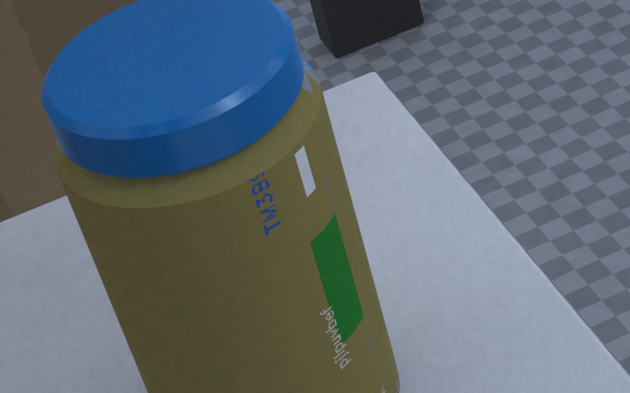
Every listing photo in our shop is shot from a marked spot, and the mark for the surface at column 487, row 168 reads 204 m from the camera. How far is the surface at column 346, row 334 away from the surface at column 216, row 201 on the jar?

Around 6.3cm.

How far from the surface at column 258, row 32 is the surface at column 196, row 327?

Around 7.4cm.

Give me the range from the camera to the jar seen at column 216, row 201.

Around 36.5cm.

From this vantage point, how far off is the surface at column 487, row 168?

204 m can't be right. It looks like about 204cm.

